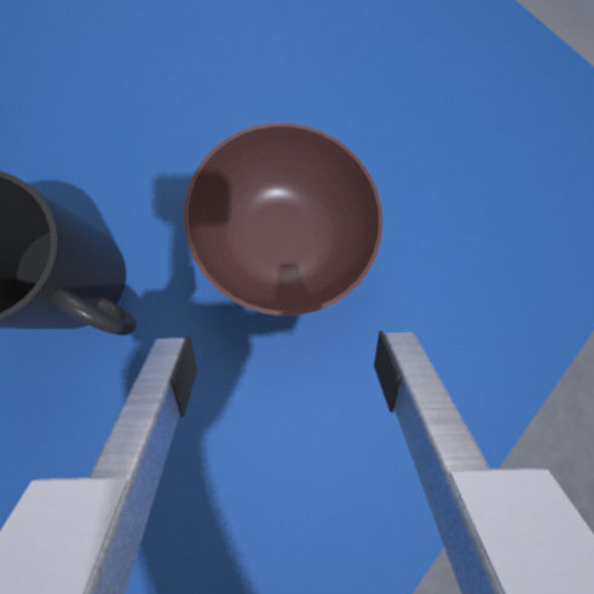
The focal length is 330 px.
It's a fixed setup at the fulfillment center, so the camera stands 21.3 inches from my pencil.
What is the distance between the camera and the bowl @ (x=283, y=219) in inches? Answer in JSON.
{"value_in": 10.8}
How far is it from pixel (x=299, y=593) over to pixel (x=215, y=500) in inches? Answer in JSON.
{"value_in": 3.6}
